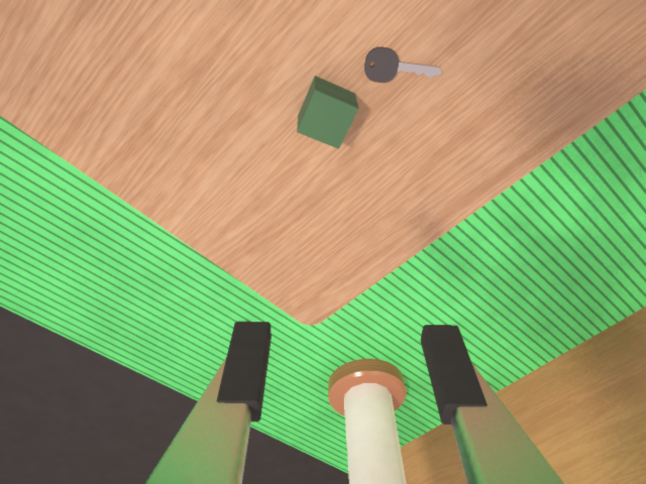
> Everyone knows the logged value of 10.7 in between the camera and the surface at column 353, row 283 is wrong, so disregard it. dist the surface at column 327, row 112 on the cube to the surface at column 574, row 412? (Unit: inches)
21.5 in
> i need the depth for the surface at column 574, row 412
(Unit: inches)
25.1 in
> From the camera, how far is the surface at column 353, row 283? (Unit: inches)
18.8 in
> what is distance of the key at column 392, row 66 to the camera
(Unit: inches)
13.8 in
